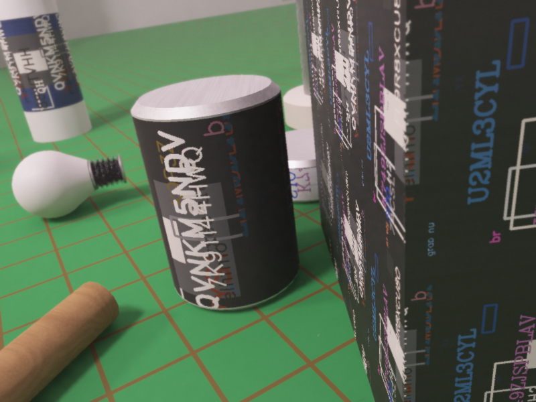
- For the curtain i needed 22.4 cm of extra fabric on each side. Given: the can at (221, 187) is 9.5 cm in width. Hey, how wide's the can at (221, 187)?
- 9.5 cm
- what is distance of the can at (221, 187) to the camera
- 29.3 cm
